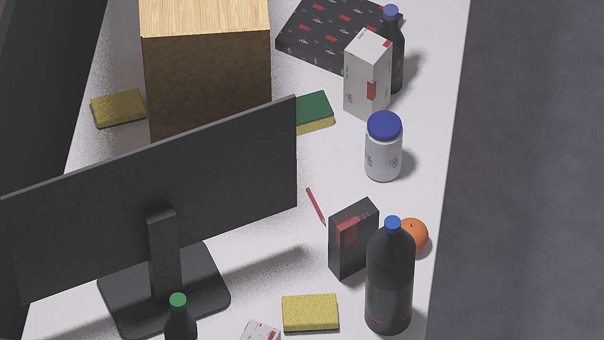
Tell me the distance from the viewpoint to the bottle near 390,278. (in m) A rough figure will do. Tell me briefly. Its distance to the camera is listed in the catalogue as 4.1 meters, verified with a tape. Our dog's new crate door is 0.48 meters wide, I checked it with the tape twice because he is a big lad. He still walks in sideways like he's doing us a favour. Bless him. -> The stated value is 4.1 meters.
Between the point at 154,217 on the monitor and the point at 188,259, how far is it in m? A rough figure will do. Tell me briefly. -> 0.3 meters
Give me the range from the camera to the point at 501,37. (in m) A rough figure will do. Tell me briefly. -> The depth is 5.6 meters.
